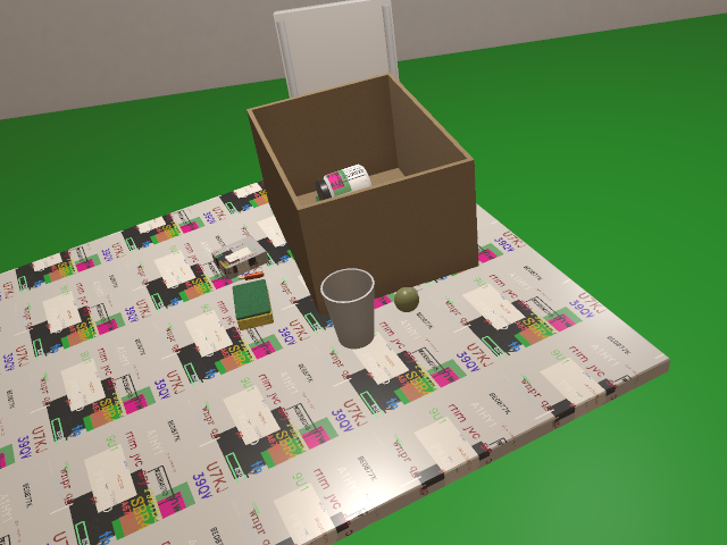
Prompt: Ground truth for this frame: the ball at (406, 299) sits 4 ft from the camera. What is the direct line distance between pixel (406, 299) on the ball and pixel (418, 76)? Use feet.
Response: Approximately 10 ft

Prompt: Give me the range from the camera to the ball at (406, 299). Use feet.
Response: 4 ft

